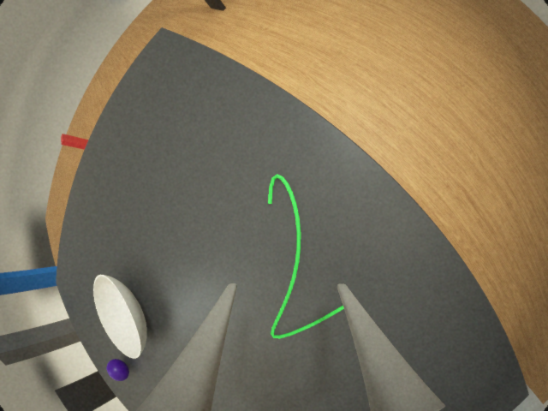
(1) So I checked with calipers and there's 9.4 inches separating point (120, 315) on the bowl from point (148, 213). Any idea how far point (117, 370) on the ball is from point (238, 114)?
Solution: ~23 inches.
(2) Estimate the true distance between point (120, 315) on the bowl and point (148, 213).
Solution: 9.4 inches.
